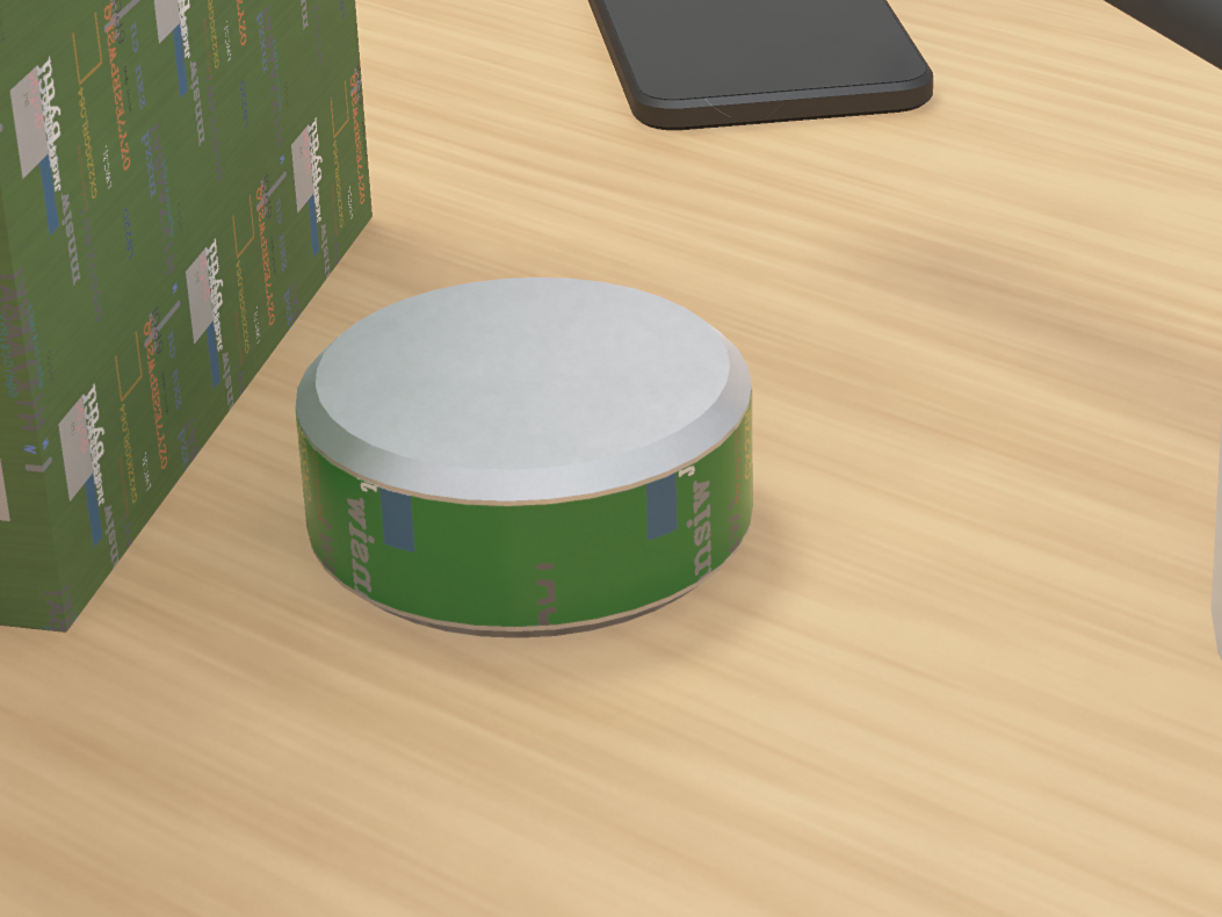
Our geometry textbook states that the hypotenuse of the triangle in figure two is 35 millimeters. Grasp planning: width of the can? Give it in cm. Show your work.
Distance from the camera ≈ 53.6 cm
Opposite edges: (300, 469), (752, 445)
Apparent size = √((752 - 300)² + (469 - 445)²) = 453 px
Focal length ≈ 2910 px
Real size = distance from the camera · apparent size / focal length = 53.6 · 453 / 2910 = 8.3 cm
